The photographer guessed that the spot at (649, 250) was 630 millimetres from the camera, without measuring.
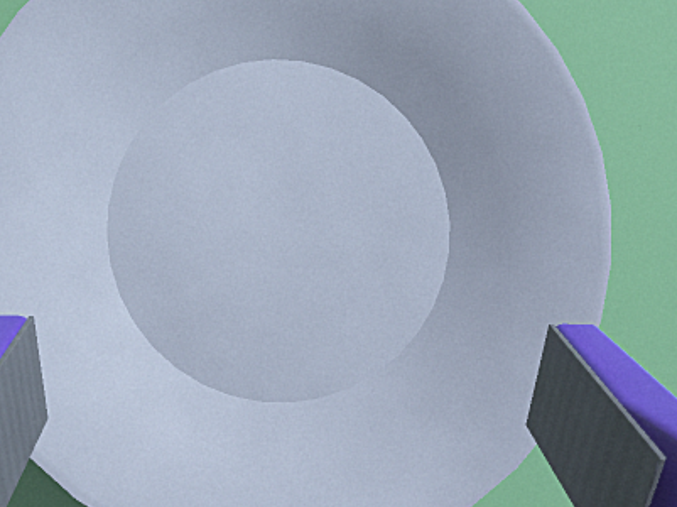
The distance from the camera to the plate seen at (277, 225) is 183 millimetres.
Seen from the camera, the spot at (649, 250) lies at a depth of 208 millimetres.
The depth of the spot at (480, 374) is 182 millimetres.
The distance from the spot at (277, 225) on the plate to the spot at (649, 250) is 113 millimetres.
